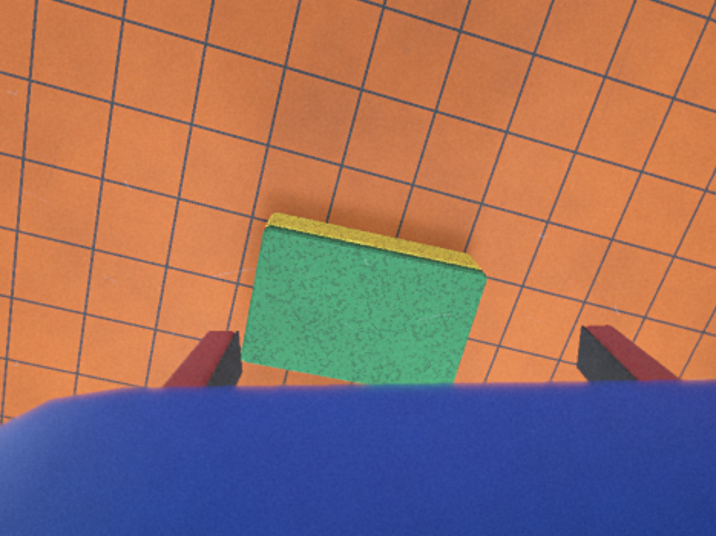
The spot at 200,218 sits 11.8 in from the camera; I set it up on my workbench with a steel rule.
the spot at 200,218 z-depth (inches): 11.8
